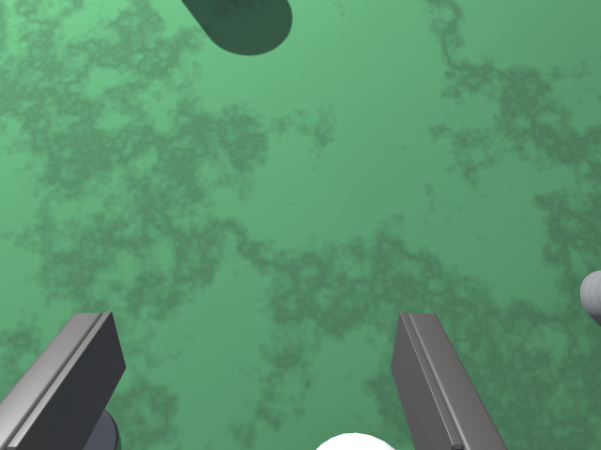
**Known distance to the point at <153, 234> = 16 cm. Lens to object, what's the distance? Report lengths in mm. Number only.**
160

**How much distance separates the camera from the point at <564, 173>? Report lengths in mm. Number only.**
173

